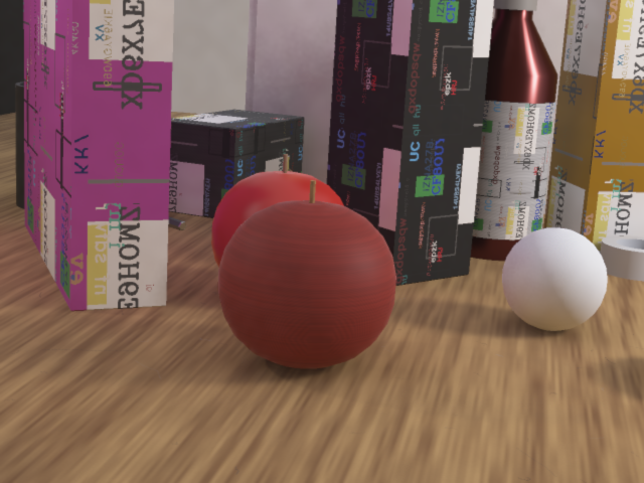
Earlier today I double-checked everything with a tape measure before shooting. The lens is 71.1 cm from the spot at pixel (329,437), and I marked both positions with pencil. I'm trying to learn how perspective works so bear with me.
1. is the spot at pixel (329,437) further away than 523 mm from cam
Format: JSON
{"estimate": true}
